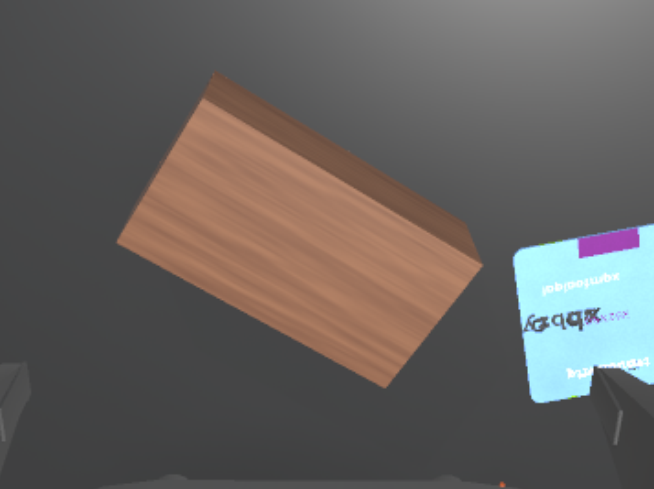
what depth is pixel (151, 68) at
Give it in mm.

224 mm

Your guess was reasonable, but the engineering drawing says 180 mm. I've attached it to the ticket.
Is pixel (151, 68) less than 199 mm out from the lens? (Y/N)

Y

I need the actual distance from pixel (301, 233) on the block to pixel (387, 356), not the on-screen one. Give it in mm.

34 mm

